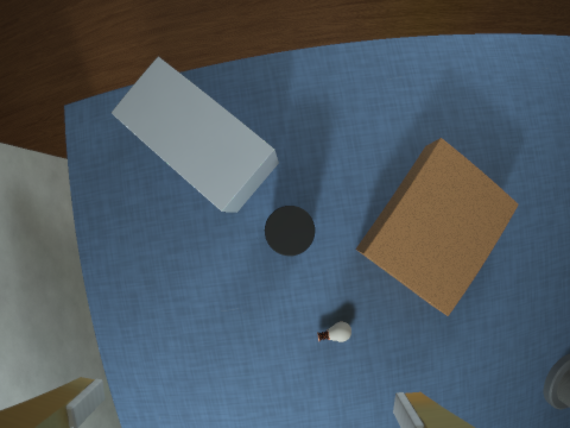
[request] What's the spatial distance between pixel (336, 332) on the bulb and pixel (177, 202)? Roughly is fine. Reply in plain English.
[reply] Straight line: 25 cm.
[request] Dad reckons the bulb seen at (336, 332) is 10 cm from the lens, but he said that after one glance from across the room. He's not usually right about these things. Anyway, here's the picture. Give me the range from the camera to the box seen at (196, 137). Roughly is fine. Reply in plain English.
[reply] About 37 cm from the camera.
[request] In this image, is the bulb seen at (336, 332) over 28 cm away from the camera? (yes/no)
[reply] Yes
